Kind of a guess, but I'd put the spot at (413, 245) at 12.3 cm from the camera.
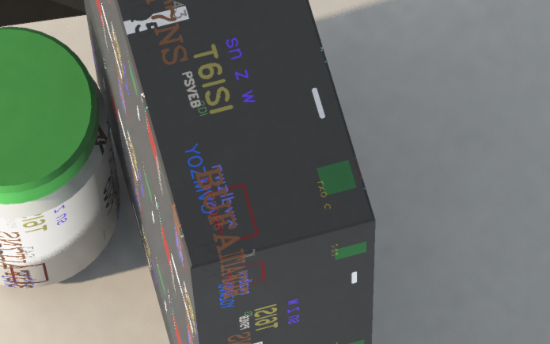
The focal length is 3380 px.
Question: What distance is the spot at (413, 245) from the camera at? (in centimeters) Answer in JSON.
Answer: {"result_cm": 130.3}

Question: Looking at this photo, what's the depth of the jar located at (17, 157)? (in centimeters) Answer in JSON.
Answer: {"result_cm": 121.1}

